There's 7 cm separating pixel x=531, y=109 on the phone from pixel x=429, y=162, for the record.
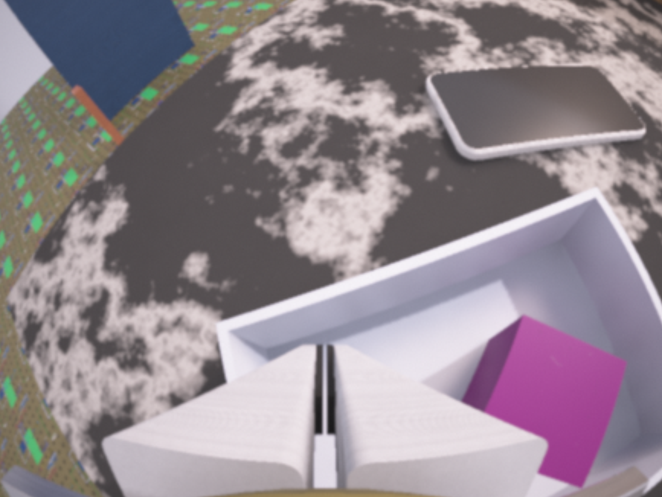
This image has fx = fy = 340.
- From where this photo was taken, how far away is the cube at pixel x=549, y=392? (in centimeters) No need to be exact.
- Roughly 7 cm.
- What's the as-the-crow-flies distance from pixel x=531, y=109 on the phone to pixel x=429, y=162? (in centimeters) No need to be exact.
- 7 cm.
